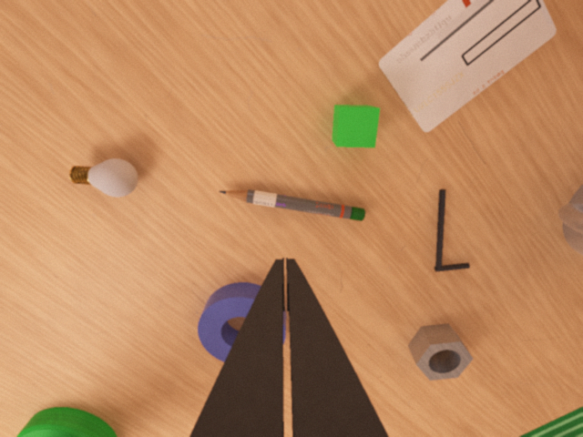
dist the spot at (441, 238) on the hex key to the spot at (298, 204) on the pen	4.2 in
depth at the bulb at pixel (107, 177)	7.5 in
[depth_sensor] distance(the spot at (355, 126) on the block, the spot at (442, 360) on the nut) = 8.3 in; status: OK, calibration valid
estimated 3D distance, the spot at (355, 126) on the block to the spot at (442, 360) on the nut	8.3 in
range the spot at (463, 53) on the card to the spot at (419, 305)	7 in
